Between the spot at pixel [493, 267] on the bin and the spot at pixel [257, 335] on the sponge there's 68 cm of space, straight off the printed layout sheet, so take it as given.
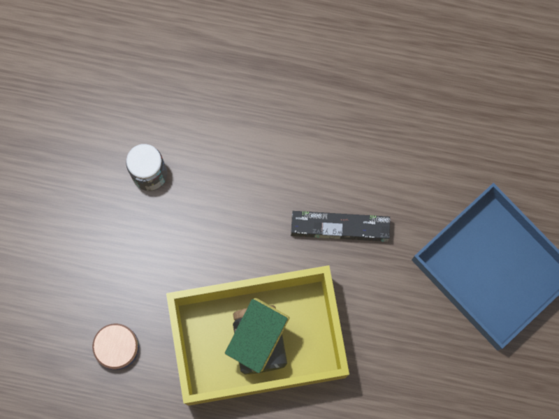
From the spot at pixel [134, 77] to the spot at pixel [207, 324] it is 71 cm.
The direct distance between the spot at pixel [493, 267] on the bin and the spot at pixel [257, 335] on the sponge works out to 68 cm.
